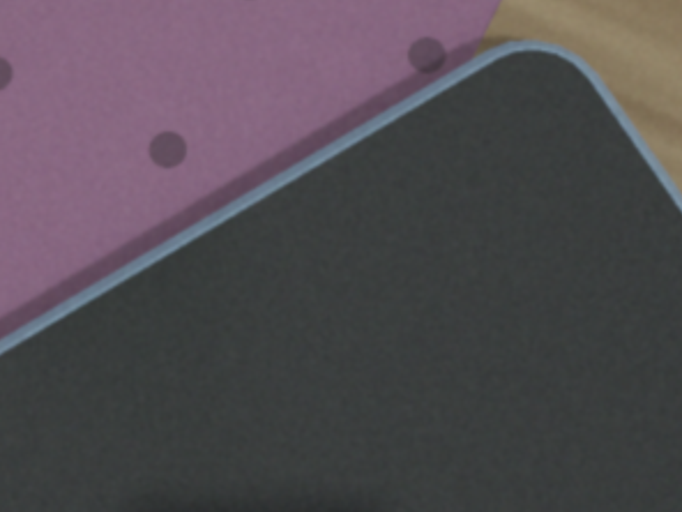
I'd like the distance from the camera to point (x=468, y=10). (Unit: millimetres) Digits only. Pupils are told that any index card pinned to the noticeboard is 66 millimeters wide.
188

